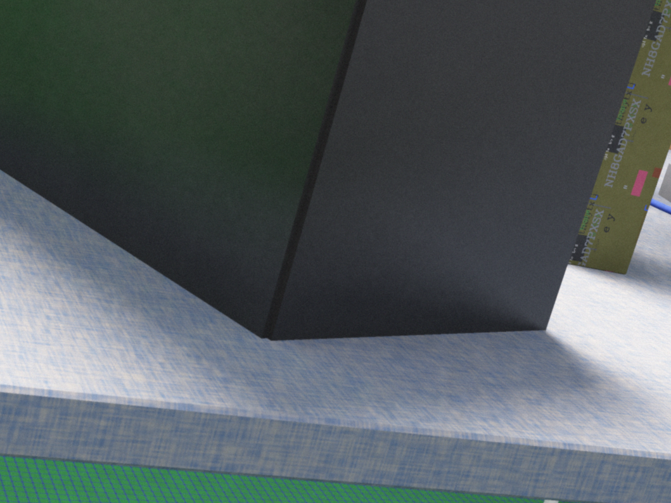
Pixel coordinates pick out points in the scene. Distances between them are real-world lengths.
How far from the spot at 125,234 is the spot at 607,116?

257 mm

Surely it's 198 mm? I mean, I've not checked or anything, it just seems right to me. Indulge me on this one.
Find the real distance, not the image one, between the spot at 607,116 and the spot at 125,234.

257 mm

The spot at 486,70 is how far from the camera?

622 mm

